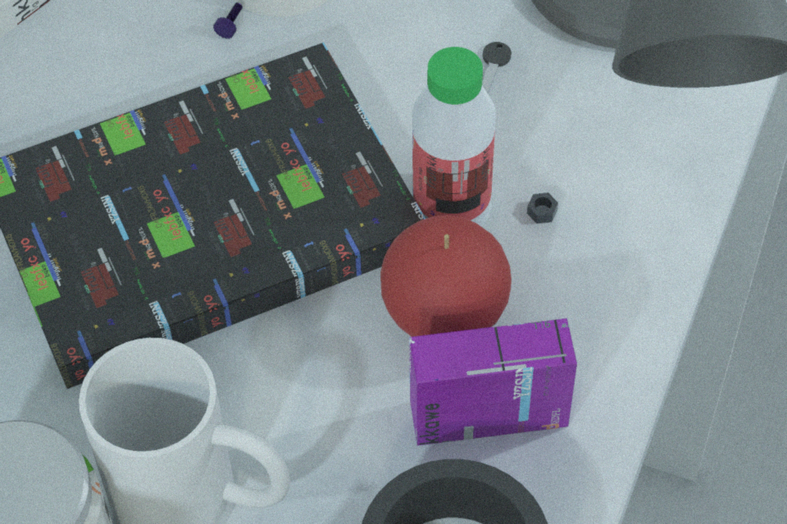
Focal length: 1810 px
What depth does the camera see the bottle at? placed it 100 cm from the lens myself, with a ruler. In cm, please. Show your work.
Depth: about 100.0 cm (as stated)
There's nothing to calculate: the depth is 100.0 cm.
